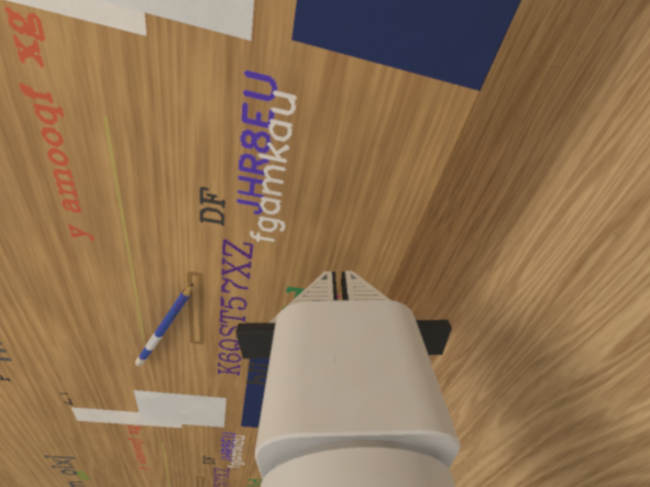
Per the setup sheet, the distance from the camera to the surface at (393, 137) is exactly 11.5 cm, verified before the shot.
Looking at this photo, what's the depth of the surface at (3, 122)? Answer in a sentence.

The depth of the surface at (3, 122) is 10.8 cm.

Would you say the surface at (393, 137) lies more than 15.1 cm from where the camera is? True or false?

False.

